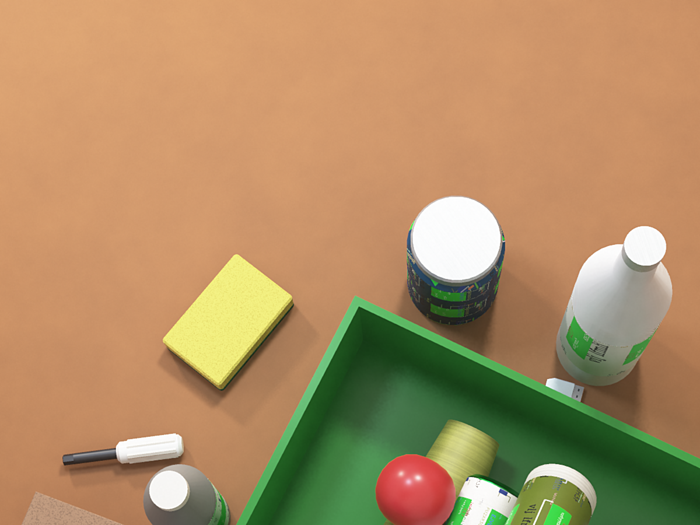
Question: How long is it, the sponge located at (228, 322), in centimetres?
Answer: I make the sponge located at (228, 322) about 11 centimetres.

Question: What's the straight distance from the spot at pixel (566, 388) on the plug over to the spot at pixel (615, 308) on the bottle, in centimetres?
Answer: Looks like 21 centimetres.

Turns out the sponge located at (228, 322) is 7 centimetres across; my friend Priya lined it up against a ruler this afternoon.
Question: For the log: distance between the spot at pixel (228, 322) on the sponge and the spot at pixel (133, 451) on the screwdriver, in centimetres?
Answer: It comes to 14 centimetres.

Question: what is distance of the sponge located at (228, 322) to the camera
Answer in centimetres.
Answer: That's 135 centimetres.

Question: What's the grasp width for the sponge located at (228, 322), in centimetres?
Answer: 7 centimetres

